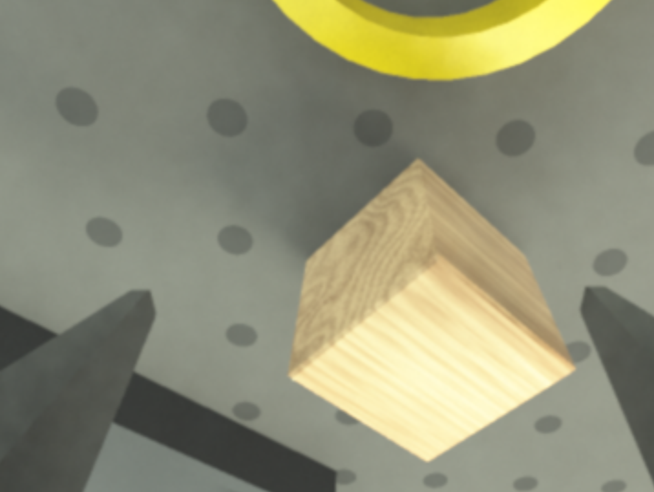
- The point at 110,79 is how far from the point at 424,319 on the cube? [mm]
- approx. 109 mm
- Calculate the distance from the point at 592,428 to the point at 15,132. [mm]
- approx. 243 mm
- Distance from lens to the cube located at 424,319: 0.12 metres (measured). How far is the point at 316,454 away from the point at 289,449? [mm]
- approx. 12 mm
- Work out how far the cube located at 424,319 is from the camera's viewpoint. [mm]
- 120 mm
